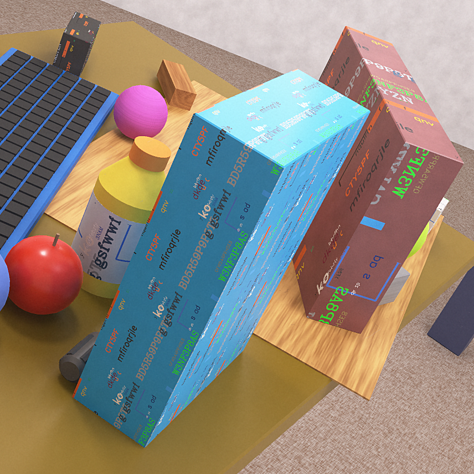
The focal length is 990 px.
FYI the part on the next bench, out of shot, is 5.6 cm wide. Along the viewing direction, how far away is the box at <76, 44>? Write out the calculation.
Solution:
True size ≈ 3.4 cm
Opposite edges: (61, 38), (90, 49)
Size in the image = √((90 - 61)² + (49 - 38)²) = 31 px
Depth = focal length × true size / size in the image = 990 × 3.4 / 31 = 108.6 cm
